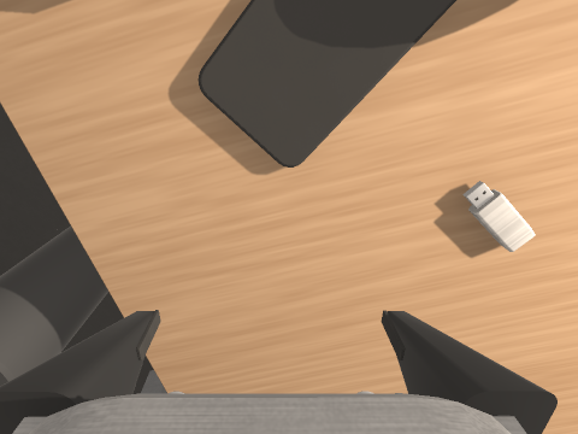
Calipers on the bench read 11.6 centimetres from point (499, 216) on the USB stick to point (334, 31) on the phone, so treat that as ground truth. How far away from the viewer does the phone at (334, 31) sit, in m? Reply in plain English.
In camera coordinates, the phone at (334, 31) has a depth of 0.128 meters.
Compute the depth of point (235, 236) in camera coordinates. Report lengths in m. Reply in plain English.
The camera is separated from point (235, 236) by 0.168 meters.
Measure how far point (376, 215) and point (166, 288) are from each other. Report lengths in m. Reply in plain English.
As the crow flies, point (376, 215) to point (166, 288) is 0.123 meters.
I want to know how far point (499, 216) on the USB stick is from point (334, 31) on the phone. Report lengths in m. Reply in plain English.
The vector from point (499, 216) on the USB stick to point (334, 31) on the phone has a length of 0.116 meters.
